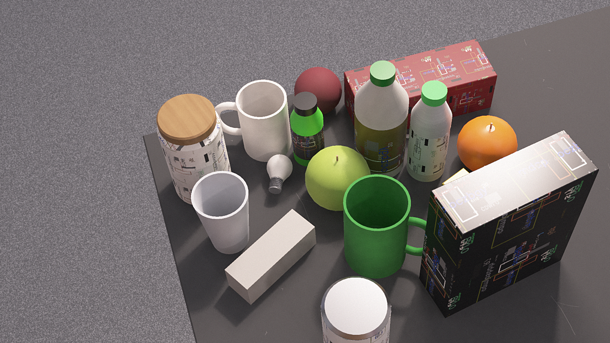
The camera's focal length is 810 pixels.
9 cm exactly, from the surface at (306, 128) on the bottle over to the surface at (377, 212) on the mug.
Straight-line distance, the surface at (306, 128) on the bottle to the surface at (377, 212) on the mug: 9 cm.
